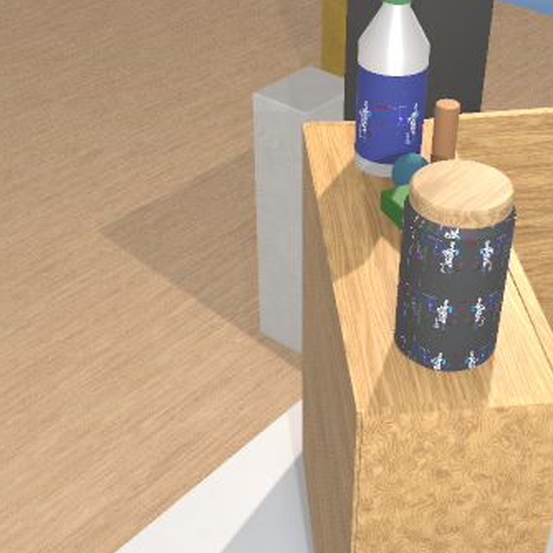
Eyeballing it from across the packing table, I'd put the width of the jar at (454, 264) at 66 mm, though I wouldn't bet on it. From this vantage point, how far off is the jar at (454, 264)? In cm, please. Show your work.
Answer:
Physical span ≈ 7.9 cm
Endpoints: (399, 261), (506, 269)
Span in the image = √((506 − 399)² + (269 − 261)²) = 107 px
Focal length ≈ 980 px
Depth = focal length × physical span / span in the image = 980 × 7.9 / 107 = 72.4 cm
